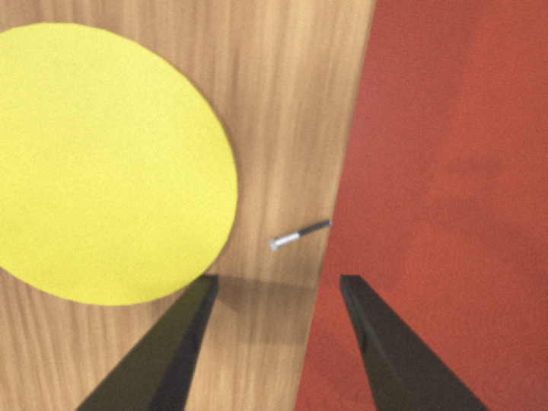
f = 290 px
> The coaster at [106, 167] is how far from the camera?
10.1 cm
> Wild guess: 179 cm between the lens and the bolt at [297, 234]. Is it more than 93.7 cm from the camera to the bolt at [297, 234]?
no
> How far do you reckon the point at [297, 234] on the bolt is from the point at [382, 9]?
75.7 cm
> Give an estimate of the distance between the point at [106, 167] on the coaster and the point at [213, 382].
11.5 cm
